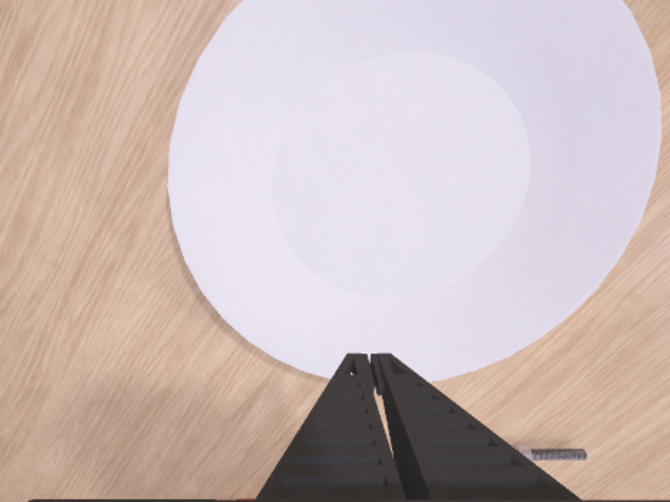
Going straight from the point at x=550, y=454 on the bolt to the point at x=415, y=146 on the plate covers 0.256 m.
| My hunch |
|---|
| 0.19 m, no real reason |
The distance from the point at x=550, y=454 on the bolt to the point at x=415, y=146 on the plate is 0.256 m.
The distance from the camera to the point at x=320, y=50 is 0.215 m.
